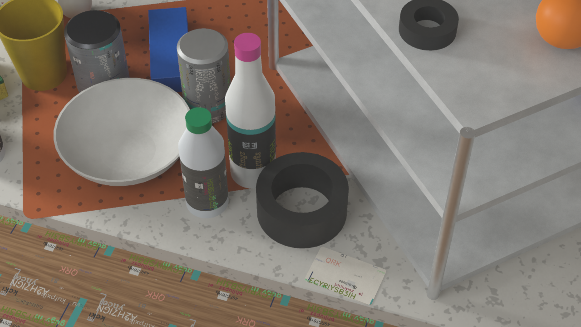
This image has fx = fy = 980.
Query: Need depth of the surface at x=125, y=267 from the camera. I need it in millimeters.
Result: 2300 mm
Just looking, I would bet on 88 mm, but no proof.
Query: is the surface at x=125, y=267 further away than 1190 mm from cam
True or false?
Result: True
